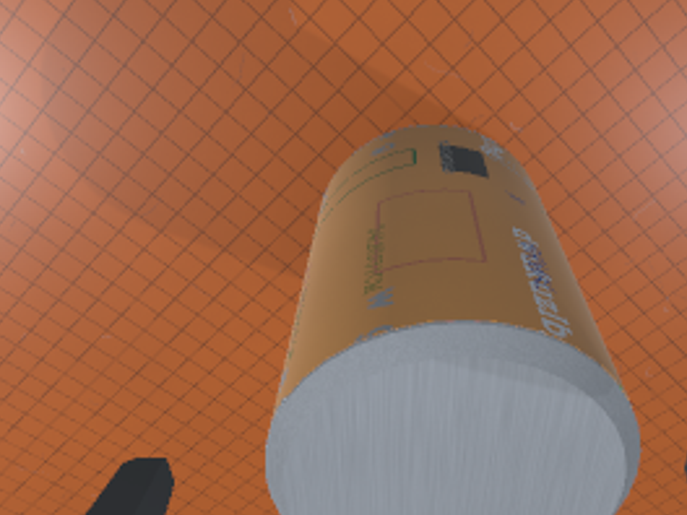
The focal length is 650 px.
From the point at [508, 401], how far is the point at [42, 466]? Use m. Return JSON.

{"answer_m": 0.244}

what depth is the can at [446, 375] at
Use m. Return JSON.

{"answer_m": 0.108}

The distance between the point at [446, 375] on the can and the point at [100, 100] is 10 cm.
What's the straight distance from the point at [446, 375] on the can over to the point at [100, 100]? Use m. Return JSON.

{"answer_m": 0.1}

